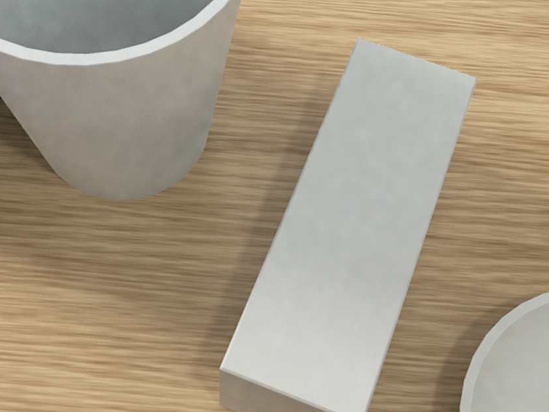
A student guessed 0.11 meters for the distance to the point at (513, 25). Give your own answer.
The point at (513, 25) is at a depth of 0.32 meters.
